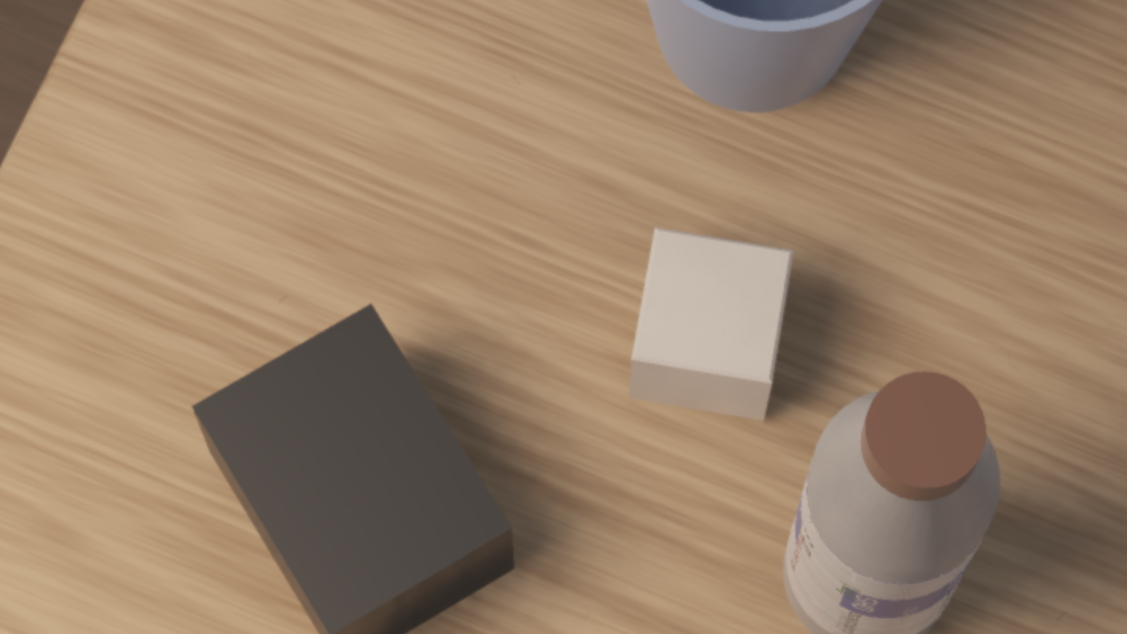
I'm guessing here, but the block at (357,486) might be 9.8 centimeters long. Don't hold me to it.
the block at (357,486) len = 8.6 centimeters
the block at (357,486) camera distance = 88.4 centimeters
